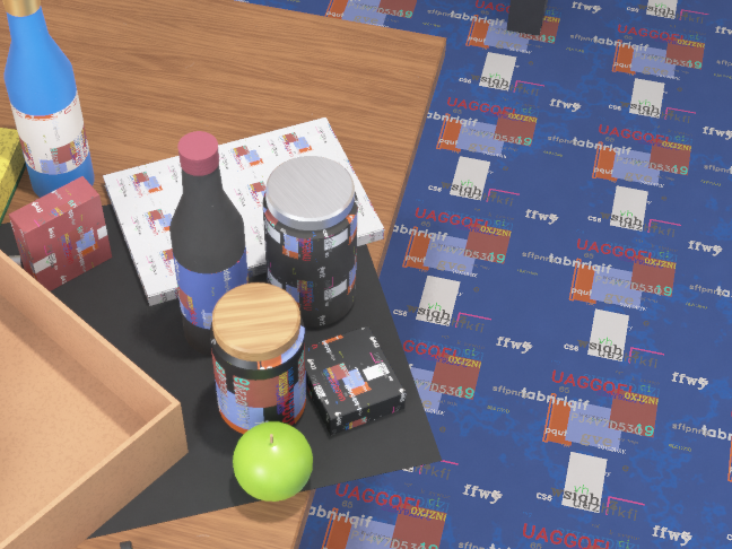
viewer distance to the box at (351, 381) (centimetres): 112.9
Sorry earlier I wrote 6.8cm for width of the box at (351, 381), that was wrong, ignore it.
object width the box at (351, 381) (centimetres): 7.4
